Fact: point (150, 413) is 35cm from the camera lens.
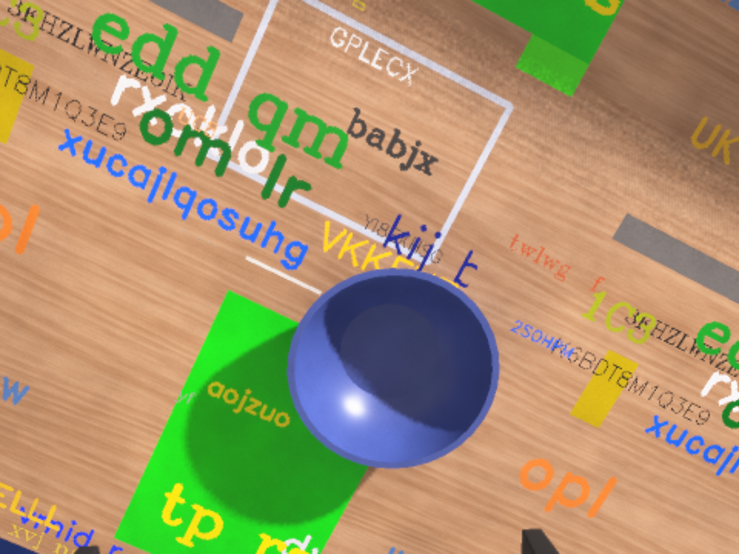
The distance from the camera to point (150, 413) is 35cm.
